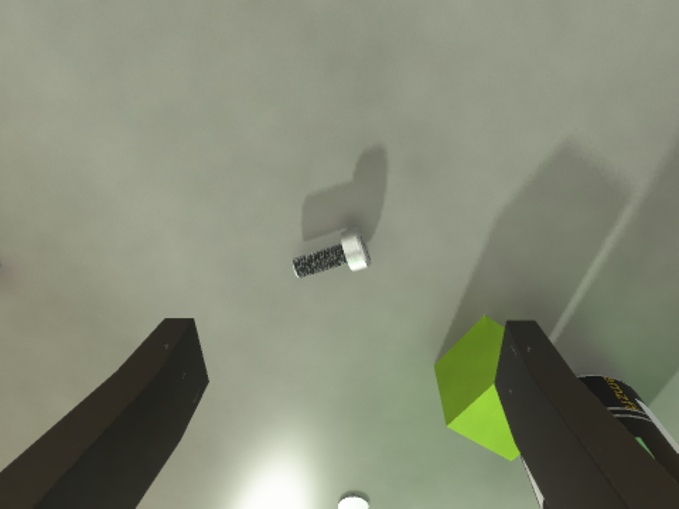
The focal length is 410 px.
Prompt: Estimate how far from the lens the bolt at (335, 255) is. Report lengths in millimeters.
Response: Somewhere near 182mm.

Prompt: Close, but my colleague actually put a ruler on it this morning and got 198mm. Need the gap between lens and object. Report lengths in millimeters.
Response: 198mm.

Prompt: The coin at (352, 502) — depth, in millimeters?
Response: 299mm from the camera.

